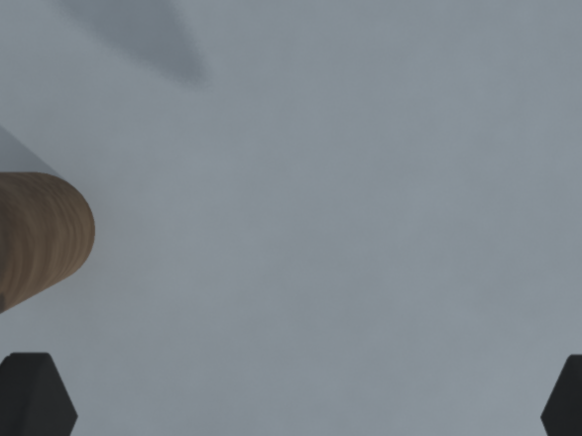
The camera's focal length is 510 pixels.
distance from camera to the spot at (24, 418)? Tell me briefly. Depth: 8.8 cm.
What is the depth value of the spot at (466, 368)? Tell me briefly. Depth: 16.4 cm.
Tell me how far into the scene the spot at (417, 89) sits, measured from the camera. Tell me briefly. The spot at (417, 89) sits about 15.5 cm away.
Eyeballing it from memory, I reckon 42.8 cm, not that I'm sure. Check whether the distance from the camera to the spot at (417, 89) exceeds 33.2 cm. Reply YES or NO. NO
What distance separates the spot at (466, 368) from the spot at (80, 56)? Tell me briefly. Estimated: 15.2 cm.
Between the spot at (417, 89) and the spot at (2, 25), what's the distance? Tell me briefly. 12 cm or so.
